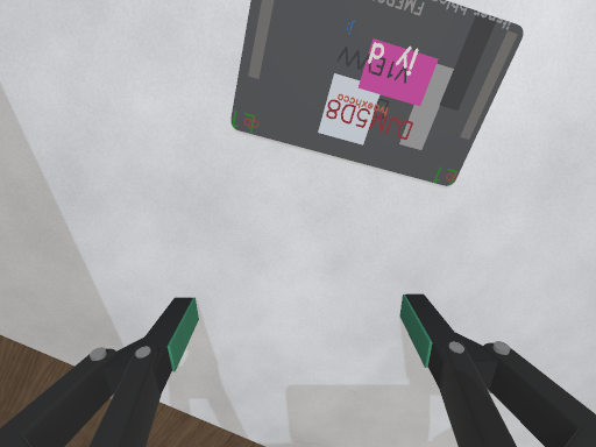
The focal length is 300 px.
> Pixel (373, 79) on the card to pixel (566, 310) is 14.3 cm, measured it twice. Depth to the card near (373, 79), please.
10.5 cm
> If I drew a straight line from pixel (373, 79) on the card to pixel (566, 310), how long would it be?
14.3 cm
